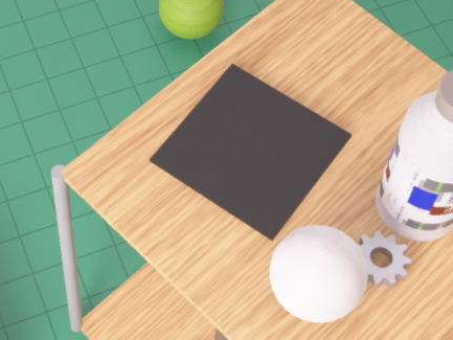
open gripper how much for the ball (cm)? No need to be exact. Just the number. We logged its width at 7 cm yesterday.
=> 7
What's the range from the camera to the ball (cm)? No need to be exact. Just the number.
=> 80
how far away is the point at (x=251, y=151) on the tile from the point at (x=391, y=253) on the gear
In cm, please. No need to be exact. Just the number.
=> 14
